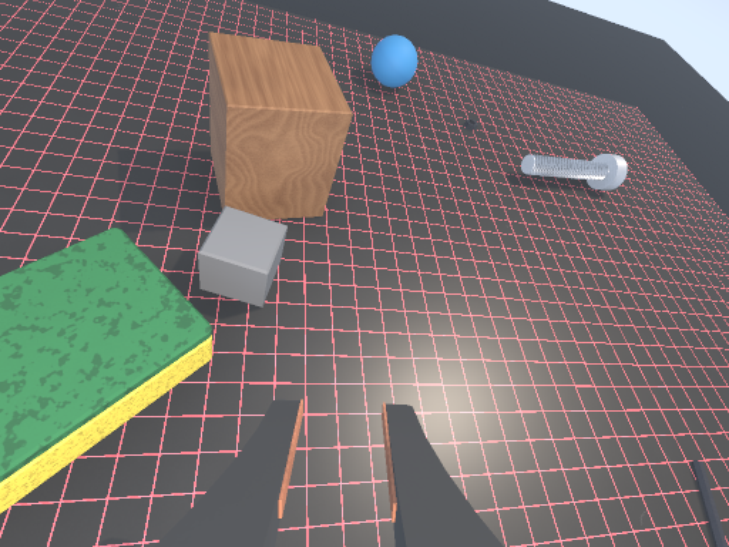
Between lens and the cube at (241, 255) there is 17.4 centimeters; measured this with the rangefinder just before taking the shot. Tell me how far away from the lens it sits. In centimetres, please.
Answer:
17.4 cm
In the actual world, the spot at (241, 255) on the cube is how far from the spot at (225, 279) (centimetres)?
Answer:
1.7 cm
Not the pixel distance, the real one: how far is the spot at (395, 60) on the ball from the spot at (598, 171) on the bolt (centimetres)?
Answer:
19.5 cm
